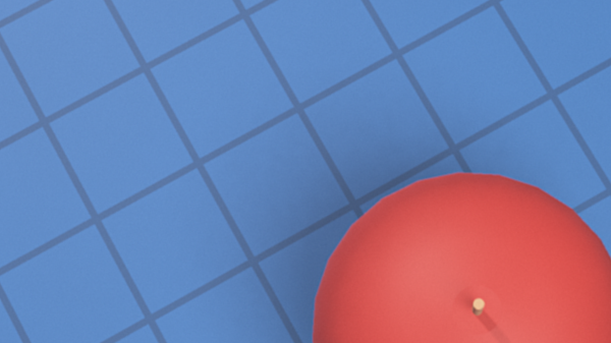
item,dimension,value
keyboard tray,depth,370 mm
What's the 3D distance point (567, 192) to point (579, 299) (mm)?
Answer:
Approx. 80 mm
